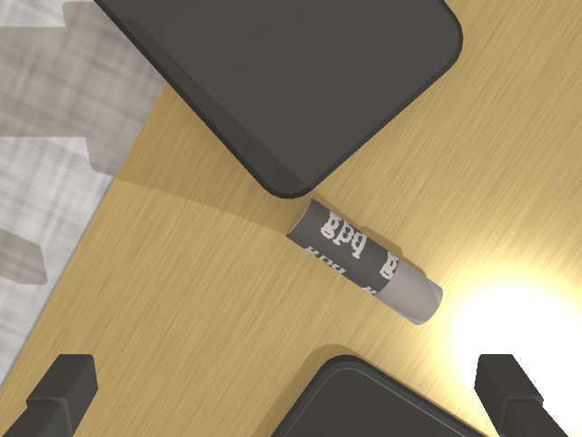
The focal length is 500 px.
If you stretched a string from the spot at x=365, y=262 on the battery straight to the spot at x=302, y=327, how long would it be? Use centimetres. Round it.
Around 3 cm, point to point.
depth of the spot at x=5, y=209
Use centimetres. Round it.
16 cm, roughly.
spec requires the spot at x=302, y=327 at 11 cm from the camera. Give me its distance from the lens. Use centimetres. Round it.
It's about 17 cm away.
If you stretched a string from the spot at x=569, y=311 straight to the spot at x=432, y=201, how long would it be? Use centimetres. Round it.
Looks like 6 cm.
